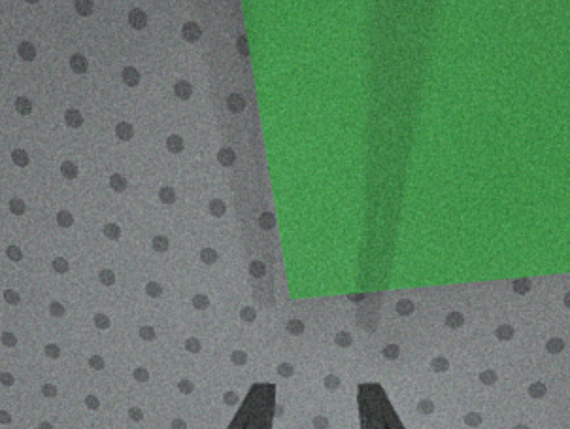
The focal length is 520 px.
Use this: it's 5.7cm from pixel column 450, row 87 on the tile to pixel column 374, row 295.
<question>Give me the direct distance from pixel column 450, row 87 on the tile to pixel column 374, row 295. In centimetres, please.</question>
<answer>5.7 centimeters</answer>
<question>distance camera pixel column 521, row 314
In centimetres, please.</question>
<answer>Roughly 13.4 centimeters</answer>
